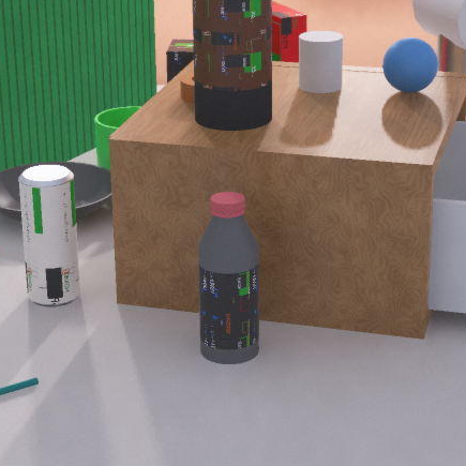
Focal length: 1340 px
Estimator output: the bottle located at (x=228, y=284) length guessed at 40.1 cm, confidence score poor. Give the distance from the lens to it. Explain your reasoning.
Actual size ~ 15.7 cm
Edges: (228, 192), (228, 363)
Size in the image = 363 - 192 = 171 px
Depth = focal length * actual size / size in the image = 1340 * 15.7 / 171 = 123.0 cm
